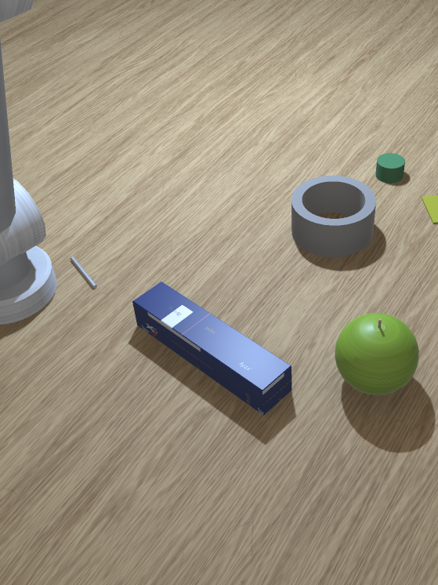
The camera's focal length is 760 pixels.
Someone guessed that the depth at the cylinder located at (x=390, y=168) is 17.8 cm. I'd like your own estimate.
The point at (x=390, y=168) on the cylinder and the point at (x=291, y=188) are 13.2 cm apart.
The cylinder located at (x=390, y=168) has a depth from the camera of 98.9 cm.
